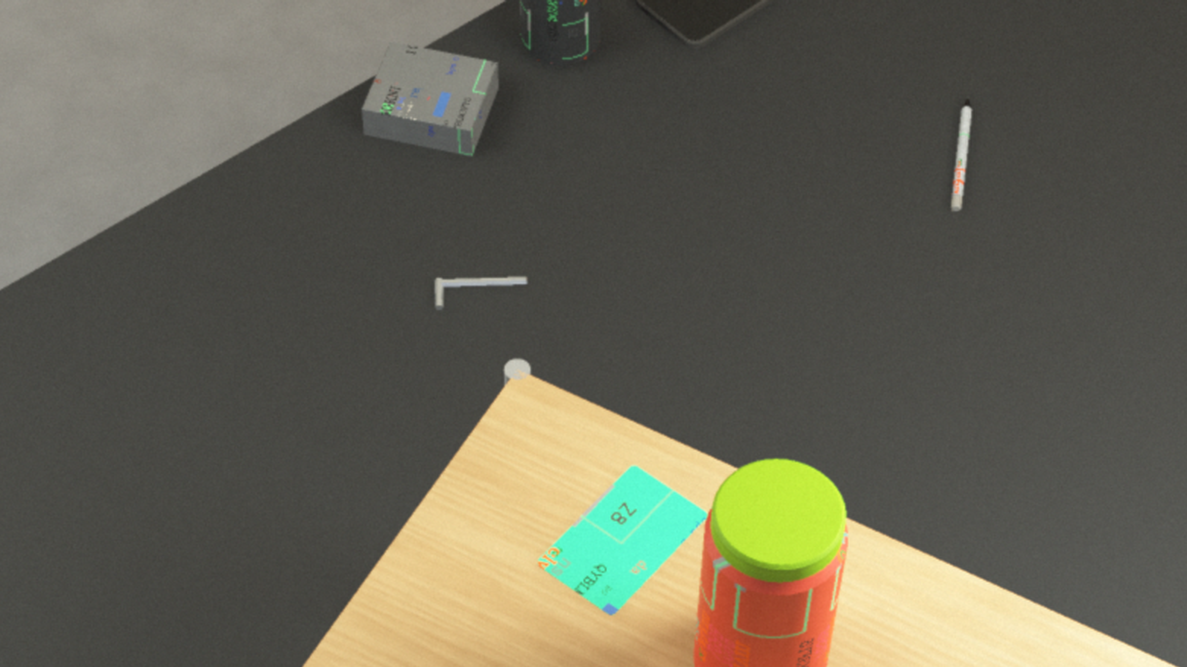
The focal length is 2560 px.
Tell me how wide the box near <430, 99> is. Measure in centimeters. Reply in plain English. That'd be about 9 centimetres.
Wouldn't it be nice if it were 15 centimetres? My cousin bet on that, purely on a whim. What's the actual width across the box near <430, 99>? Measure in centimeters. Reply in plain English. Approximately 9 centimetres.
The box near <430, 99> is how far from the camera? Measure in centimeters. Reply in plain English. Around 188 centimetres.
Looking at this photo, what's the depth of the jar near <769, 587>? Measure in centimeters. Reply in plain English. The camera is 123 centimetres from the jar near <769, 587>.
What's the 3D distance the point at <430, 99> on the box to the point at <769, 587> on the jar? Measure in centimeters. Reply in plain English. Straight line: 76 centimetres.
